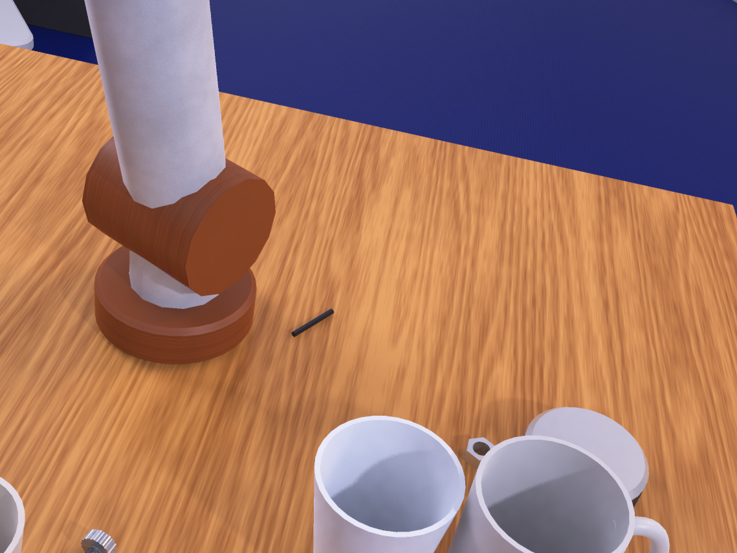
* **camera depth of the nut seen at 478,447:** 65.2 cm
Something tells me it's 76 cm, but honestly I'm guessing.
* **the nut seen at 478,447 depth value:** 65.2 cm
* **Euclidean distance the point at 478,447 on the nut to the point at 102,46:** 35.7 cm
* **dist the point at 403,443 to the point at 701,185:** 248.5 cm
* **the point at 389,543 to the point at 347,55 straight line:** 275.4 cm
